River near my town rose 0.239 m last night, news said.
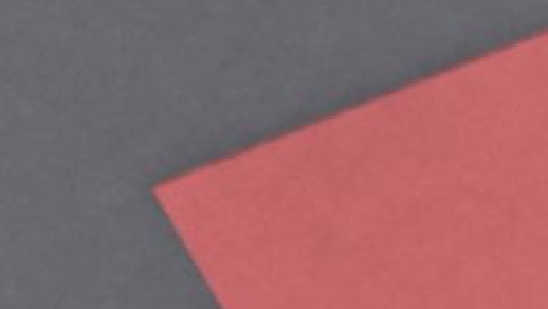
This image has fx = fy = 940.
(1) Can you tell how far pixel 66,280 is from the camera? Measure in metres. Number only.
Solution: 0.18
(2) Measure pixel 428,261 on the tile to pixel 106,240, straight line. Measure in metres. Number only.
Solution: 0.059
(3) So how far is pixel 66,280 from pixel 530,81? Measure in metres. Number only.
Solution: 0.092
